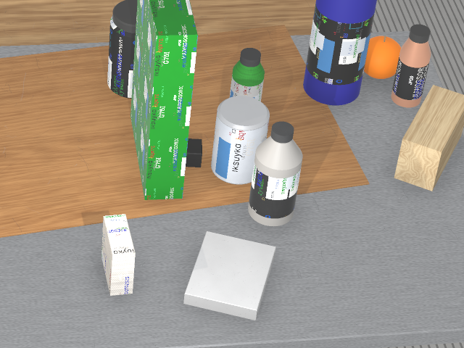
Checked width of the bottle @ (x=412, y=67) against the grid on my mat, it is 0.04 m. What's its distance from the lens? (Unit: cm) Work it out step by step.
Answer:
Physical span = 4.0 cm (given)
Edge pixels: (398, 62), (427, 68)
Span in pixels = √((427 − 398)² + (68 − 62)²) = 30 px
Focal length ≈ 1570 px
Depth = focal length × physical span / span in pixels = 1570 × 4.0 / 30 = 209.3 cm
